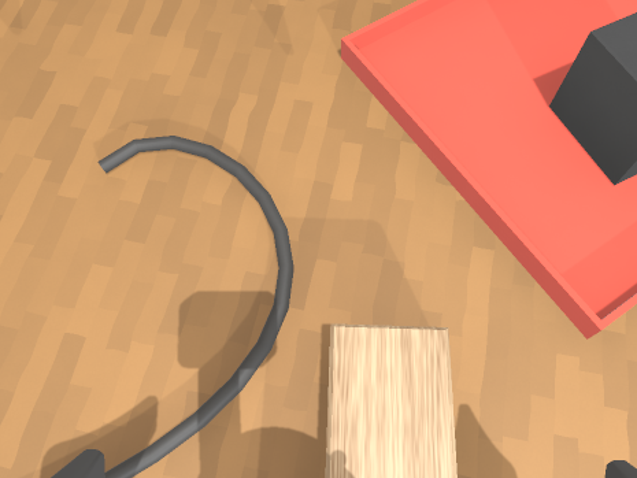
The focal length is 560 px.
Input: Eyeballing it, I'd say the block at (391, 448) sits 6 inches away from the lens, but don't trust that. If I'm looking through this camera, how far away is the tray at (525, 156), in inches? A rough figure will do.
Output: 10 inches.
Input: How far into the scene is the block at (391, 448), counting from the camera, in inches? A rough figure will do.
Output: 7 inches.
